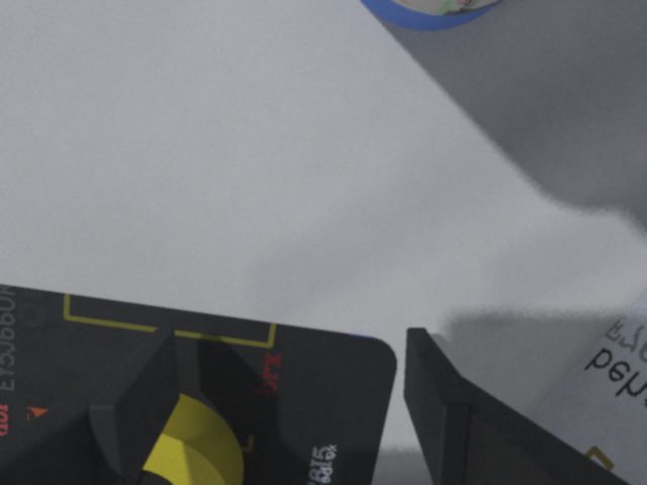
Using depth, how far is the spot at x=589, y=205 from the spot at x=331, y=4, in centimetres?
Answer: 9.2 cm
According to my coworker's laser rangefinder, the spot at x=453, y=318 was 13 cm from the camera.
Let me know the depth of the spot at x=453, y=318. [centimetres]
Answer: 13 cm
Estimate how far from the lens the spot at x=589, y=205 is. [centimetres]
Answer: 12.3 cm
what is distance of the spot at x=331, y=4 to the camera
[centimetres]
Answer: 11 cm
